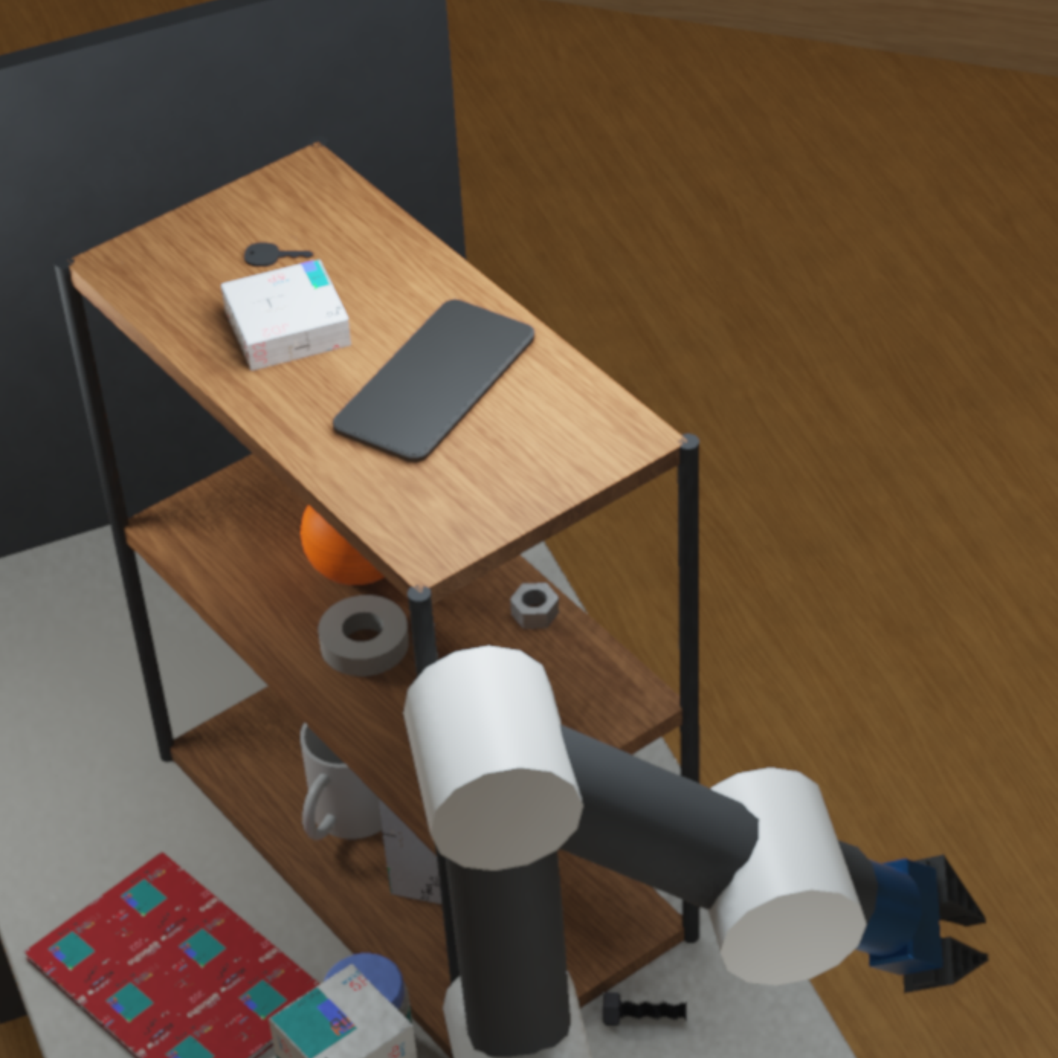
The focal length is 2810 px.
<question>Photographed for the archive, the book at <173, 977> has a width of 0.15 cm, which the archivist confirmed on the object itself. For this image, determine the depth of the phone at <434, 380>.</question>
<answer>about 1.94 m</answer>
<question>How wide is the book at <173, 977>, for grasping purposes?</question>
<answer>0.15 cm can't be right. It looks like about 0.15 m.</answer>
